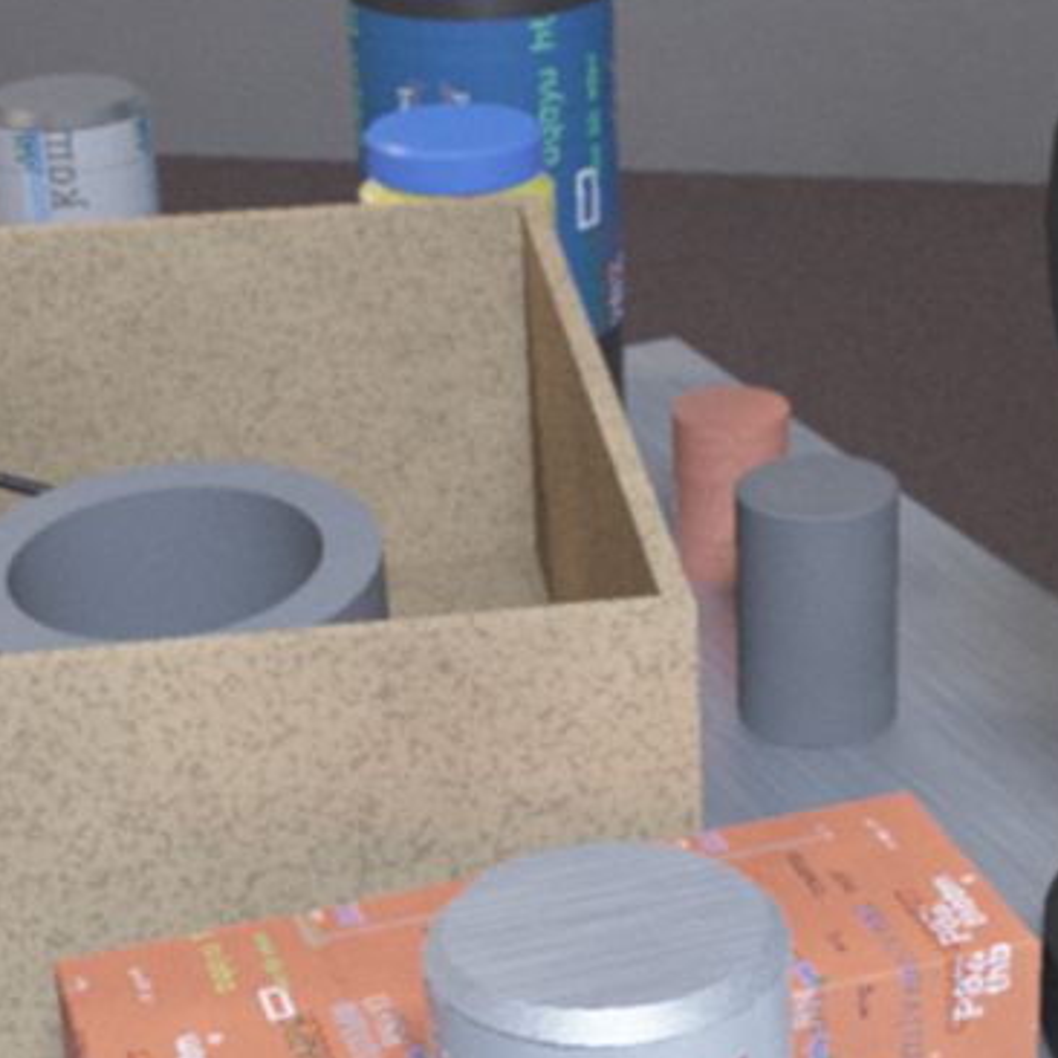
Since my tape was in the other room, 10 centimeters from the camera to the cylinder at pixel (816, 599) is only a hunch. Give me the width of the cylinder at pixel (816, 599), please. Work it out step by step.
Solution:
Depth ≈ 86.7 cm
Edges: (738, 601), (897, 601)
Span in the image = 897 − 738 = 159 px
Focal length ≈ 3120 px
Physical span = depth × span in the image ÷ focal length = 86.7 × 159 ÷ 3120 = 4.4 cm
